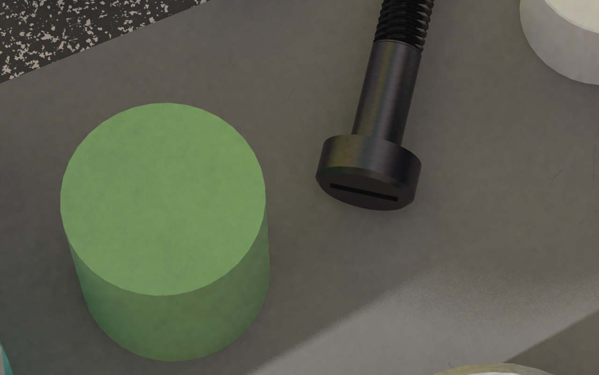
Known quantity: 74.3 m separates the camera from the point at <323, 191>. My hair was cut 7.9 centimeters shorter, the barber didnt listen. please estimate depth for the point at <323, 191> 74.3 m can't be right. It looks like about 74.3 centimeters.
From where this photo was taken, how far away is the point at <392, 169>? 71.5 centimeters
